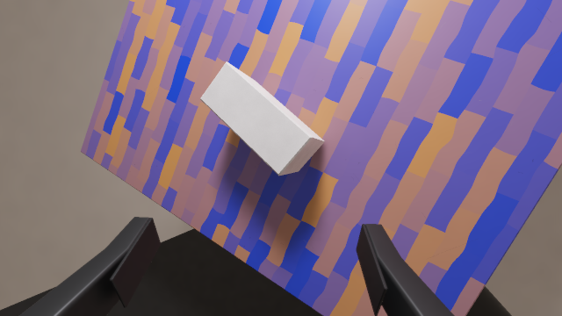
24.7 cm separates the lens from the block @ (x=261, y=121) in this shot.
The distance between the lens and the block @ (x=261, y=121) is 24.7 cm.
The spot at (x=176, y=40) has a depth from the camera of 37.1 cm.
